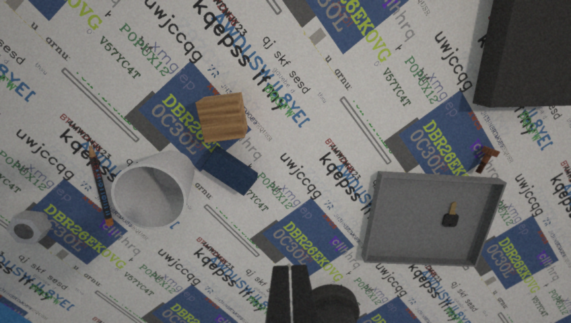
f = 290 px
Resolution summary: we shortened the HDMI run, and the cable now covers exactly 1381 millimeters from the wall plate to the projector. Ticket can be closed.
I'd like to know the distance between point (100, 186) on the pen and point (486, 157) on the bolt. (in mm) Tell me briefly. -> Roughly 503 millimeters.
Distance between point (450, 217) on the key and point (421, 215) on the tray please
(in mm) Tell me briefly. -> My estimate is 41 millimeters.
